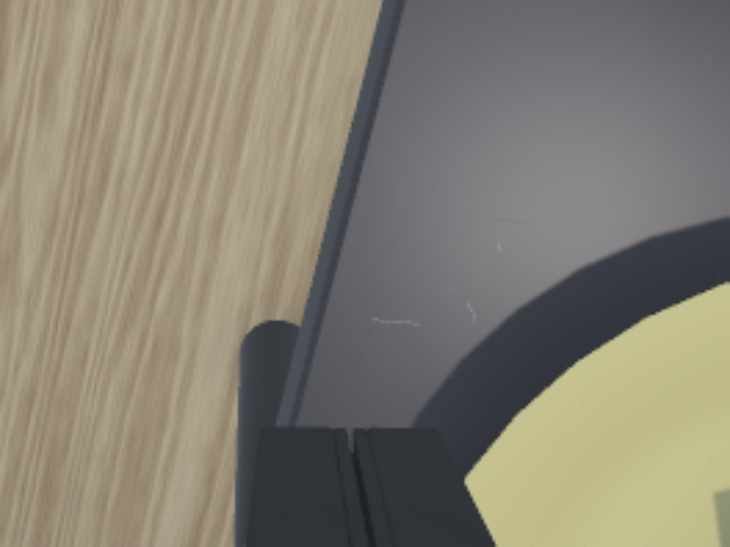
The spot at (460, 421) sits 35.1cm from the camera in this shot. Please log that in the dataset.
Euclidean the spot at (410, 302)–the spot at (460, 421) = 5.5cm
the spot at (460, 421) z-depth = 35.1cm
